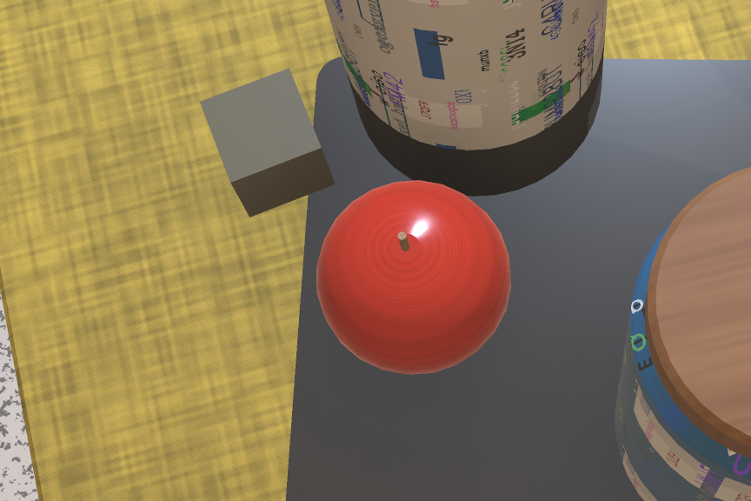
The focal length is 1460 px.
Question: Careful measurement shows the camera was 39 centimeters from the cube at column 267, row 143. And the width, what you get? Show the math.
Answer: Distance from the camera = 39.0 cm (from the question)
Edge pixels: (222, 160), (312, 125)
Size in the image = √((312 - 222)² + (160 - 125)²) = 97 px
Real size = distance from the camera · size in the image / focal length = 39.0 · 97 / 1460 = 2.6 cm
